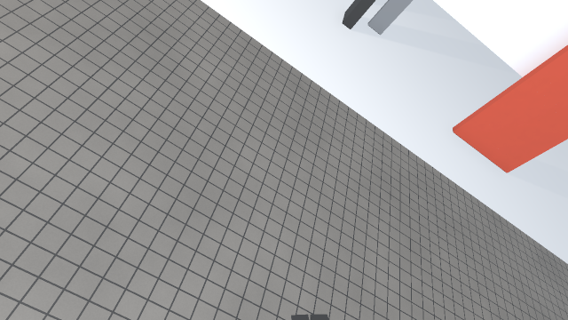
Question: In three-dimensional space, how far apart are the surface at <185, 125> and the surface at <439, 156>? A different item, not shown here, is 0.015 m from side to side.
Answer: roughly 2.222 m

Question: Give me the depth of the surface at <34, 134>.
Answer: roughly 0.226 m

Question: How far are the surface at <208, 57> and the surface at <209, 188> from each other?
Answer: roughly 0.136 m

